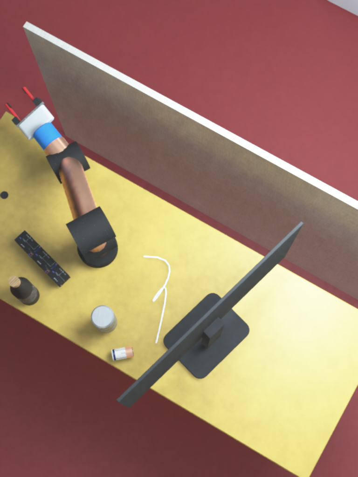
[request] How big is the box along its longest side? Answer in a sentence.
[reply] The span of the box along its longest direction is 20 centimeters.
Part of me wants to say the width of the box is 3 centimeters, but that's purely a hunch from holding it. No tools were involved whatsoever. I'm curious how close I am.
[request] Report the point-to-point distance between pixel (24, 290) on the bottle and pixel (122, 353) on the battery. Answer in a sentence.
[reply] Going straight from pixel (24, 290) on the bottle to pixel (122, 353) on the battery covers 34 centimeters.
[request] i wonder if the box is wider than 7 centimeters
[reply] No
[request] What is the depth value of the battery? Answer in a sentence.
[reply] The distance from the camera to the battery is 234 centimeters.
